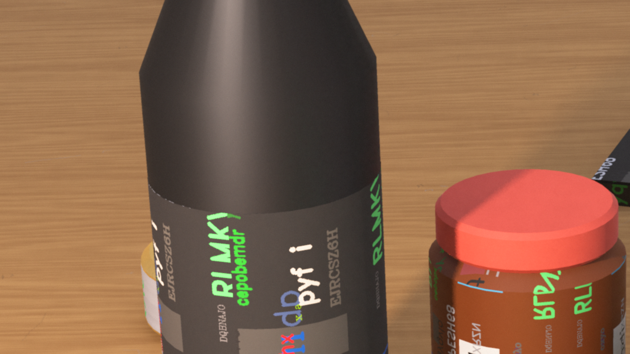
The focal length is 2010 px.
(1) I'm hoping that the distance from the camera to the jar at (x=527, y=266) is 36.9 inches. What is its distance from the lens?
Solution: 27 inches
